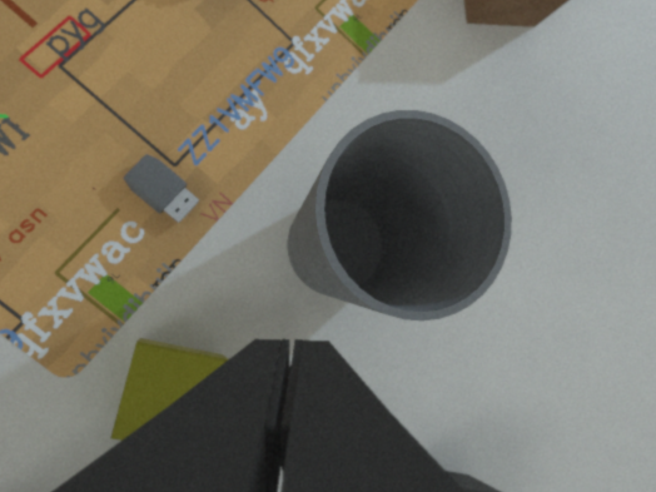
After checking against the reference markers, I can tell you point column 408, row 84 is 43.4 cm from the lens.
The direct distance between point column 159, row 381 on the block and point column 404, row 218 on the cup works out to 17.8 cm.
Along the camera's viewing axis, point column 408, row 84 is 43.4 cm out.
